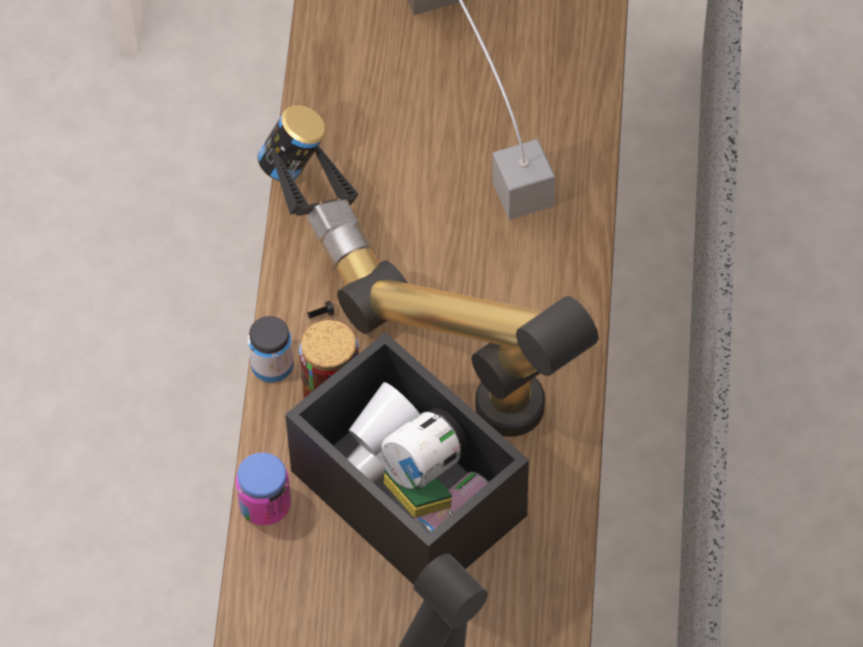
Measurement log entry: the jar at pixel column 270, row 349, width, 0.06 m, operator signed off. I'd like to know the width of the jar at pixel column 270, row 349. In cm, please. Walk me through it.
Actual span = 6.0 cm, as given
No estimate is needed, so the answer is 6.0 cm.
